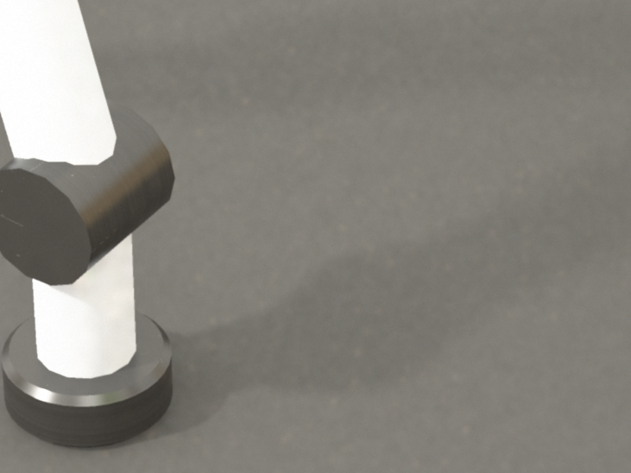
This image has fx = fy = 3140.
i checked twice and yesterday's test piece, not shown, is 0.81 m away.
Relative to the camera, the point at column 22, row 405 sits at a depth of 1.66 m.
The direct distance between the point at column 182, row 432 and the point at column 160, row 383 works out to 0.03 m.
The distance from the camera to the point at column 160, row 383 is 1.66 m.
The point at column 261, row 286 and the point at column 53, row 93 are 0.26 m apart.
